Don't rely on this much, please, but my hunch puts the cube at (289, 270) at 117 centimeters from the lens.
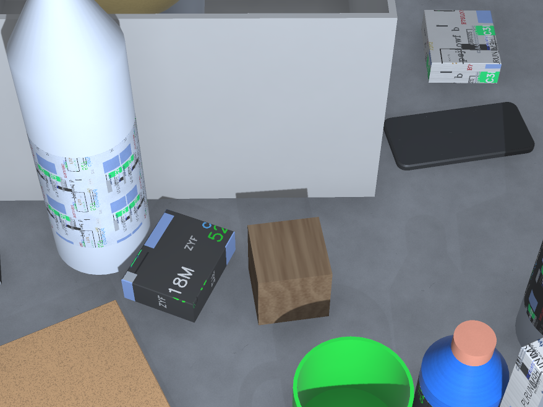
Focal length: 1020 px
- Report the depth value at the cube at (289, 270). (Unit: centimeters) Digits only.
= 85.2
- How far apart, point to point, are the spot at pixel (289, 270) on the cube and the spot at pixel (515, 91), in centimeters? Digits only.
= 37.9
